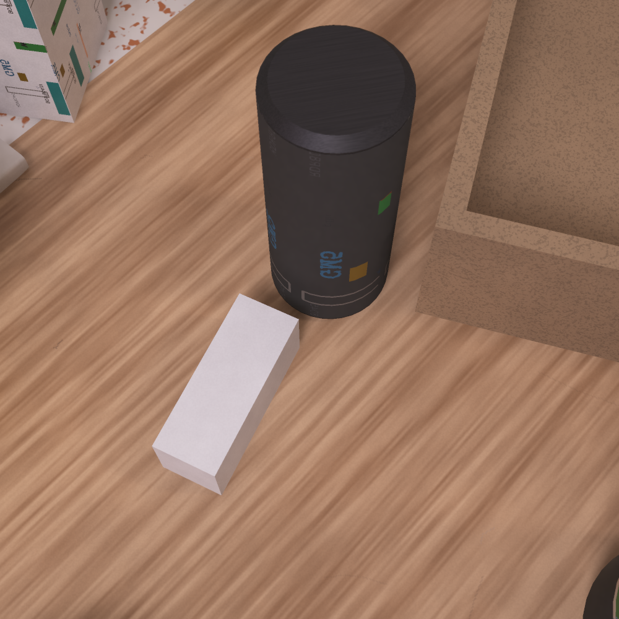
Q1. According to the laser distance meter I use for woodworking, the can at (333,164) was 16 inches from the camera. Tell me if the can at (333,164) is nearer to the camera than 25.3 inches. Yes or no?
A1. Yes

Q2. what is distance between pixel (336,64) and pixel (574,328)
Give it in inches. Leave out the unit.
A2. 8.6

